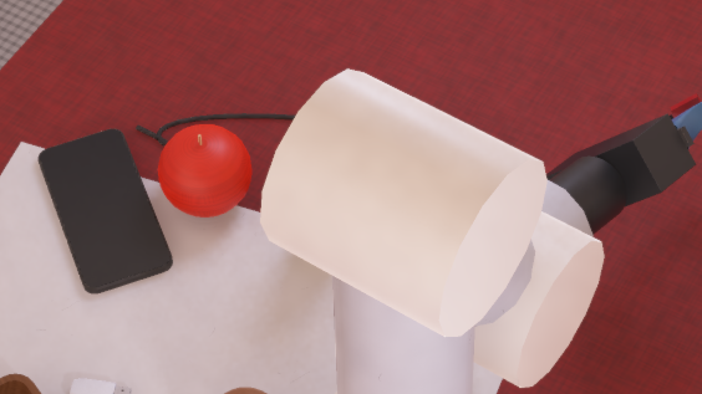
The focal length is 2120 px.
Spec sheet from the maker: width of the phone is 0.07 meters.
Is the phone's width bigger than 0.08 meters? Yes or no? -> no
